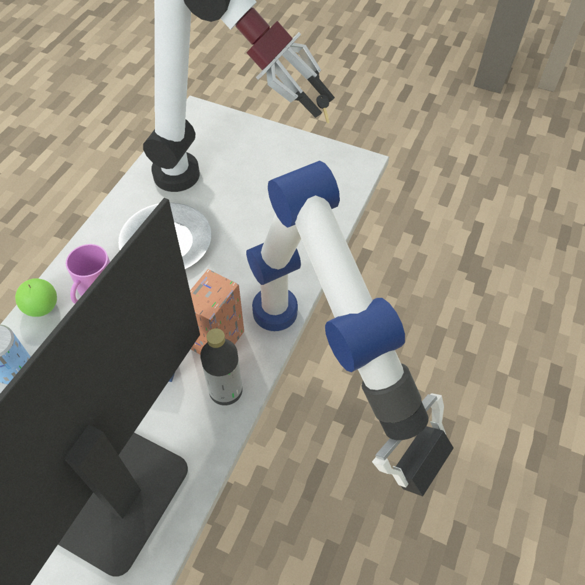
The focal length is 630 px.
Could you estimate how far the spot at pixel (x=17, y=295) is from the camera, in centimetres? 125.7
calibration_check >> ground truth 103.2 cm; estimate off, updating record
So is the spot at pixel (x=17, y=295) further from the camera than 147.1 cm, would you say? No
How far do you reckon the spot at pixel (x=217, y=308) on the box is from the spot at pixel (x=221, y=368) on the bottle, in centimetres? 9.2
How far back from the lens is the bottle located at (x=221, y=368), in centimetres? 88.1
